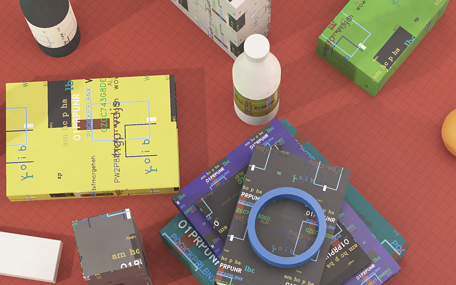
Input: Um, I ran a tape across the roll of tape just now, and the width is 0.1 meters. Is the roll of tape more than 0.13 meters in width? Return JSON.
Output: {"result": false}
